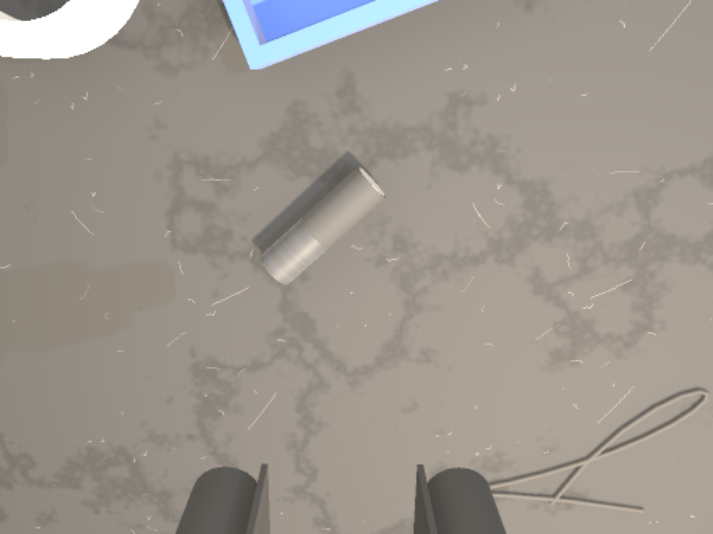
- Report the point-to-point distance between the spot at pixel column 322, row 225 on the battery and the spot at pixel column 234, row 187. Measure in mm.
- approx 53 millimetres
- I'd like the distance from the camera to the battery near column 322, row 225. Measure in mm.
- It's 291 millimetres away.
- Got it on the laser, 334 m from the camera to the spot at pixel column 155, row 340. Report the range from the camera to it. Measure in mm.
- I think there's been a mix-up: it looks like 334 millimetres, not 334 m.
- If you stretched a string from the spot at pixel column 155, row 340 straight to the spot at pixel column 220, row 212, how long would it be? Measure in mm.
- 87 millimetres
